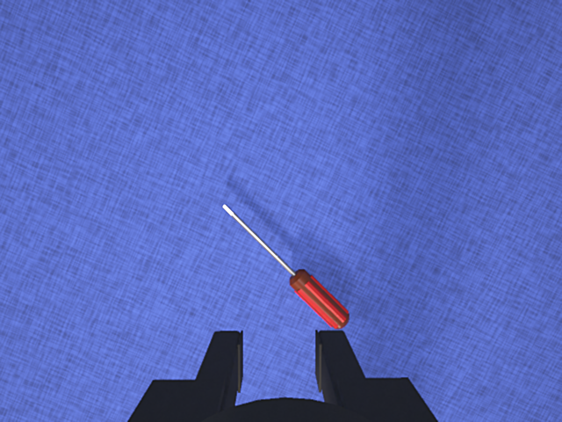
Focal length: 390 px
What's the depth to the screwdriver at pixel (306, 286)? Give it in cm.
30.8
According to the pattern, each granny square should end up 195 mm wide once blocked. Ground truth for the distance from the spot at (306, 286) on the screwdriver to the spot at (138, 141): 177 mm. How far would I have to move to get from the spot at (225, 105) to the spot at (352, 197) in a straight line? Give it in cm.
12.7
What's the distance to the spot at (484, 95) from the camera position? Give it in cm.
31.2
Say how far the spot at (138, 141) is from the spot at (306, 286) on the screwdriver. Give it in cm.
17.7
